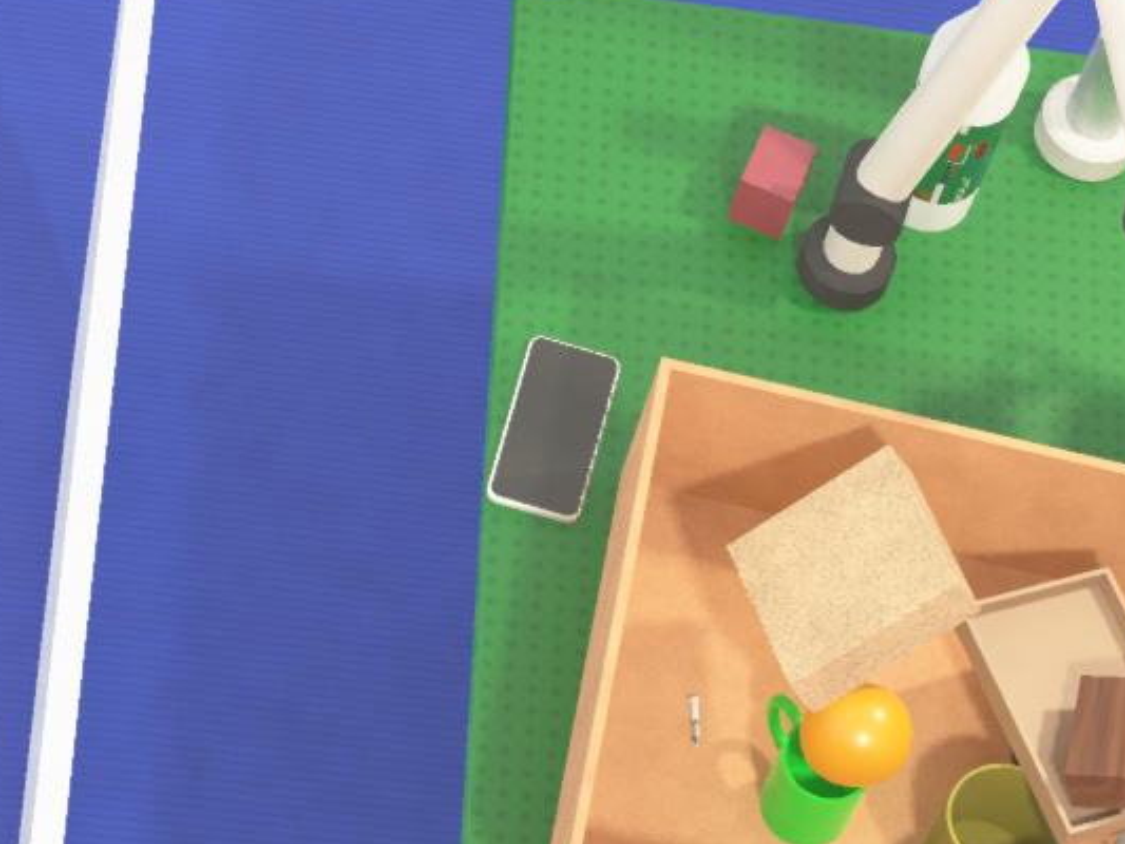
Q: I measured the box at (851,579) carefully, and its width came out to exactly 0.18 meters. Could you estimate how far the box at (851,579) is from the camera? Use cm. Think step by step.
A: Physical span = 18.0 cm (given)
Endpoints: (764, 632), (936, 526)
Span in the image = √((936 - 764)² + (632 - 526)²) = 202 px
Focal length ≈ 4560 px
Distance = focal length · physical span / span in the image = 4560 · 18.0 / 202 = 406.3 cm
